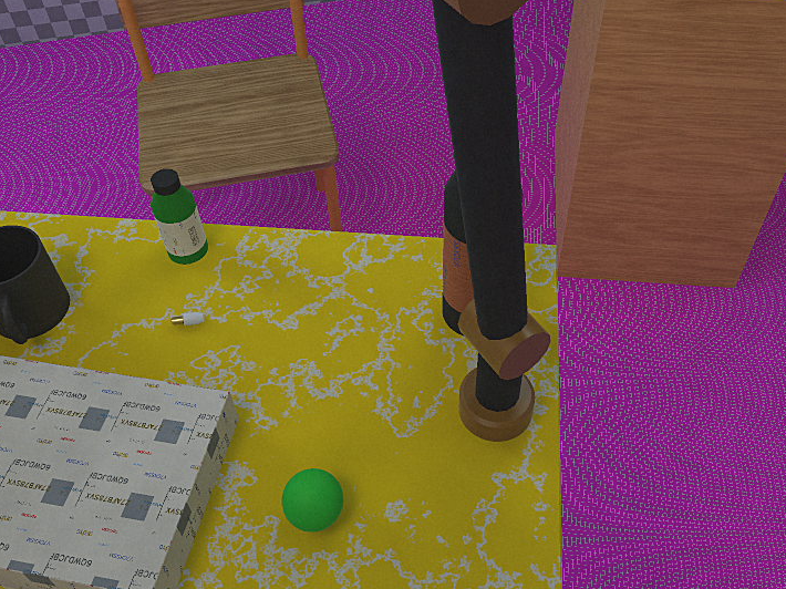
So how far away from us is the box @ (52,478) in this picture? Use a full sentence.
In camera coordinates, the box @ (52,478) has a depth of 76.1 centimetres.

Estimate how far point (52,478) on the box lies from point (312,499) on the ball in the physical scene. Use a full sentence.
The segment joining point (312,499) on the ball and point (52,478) on the box has a length of 24.1 centimetres.

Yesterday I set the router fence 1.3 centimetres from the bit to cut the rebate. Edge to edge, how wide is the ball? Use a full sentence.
The span of the ball from edge to edge is 5.5 centimetres.

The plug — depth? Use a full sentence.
Along the camera's viewing axis, the plug is 92.8 centimetres out.

